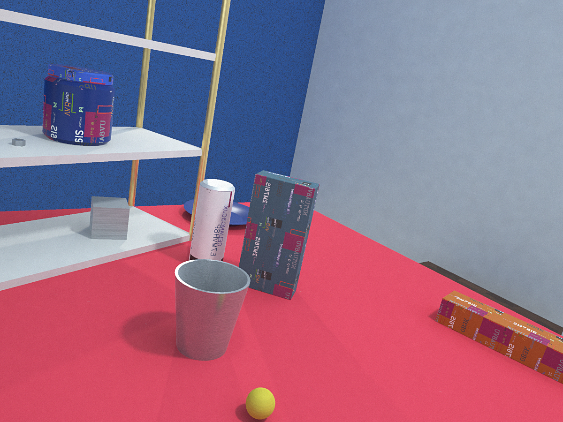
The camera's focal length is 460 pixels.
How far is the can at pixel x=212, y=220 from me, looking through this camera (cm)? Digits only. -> 68.6
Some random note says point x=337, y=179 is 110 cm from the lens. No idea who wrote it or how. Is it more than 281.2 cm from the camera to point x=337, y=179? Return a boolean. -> True
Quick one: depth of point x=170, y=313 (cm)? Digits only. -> 57.9
